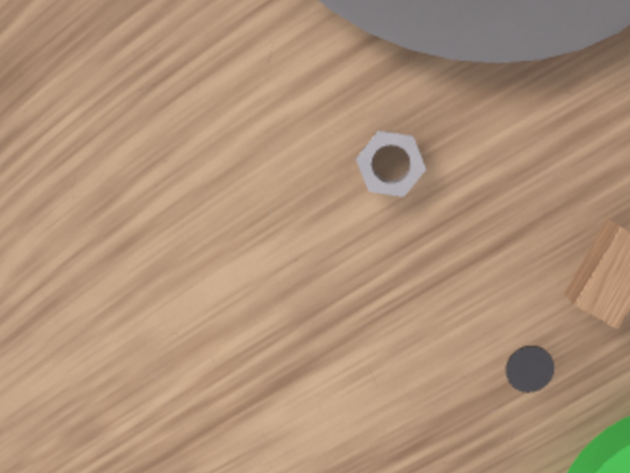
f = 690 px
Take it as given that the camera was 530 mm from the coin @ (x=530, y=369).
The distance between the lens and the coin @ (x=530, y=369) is 530 mm.
